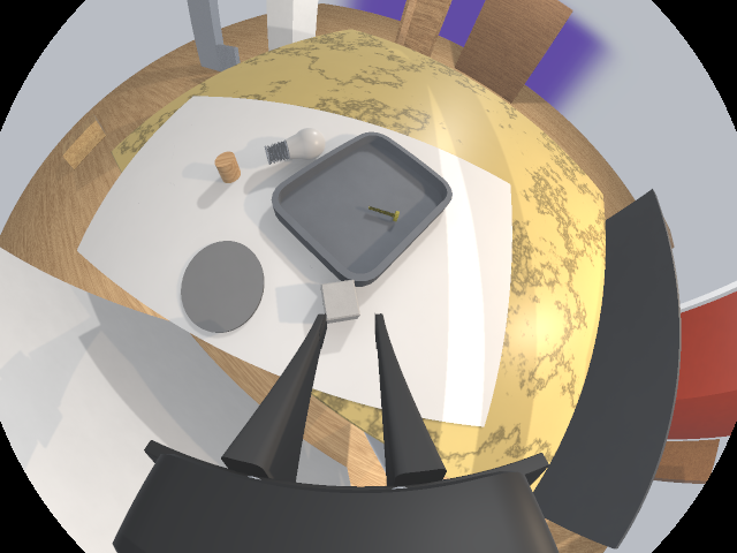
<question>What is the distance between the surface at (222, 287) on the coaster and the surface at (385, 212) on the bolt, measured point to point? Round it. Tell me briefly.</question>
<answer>Around 7 inches.</answer>
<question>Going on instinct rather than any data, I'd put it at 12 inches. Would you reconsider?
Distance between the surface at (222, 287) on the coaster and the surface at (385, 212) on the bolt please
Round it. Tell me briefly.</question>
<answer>That's roughly 7 inches.</answer>
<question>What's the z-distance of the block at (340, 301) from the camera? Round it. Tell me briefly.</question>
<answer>Depth: 8 inches.</answer>
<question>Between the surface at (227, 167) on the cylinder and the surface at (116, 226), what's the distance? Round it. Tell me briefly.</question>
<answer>approx 8 inches</answer>
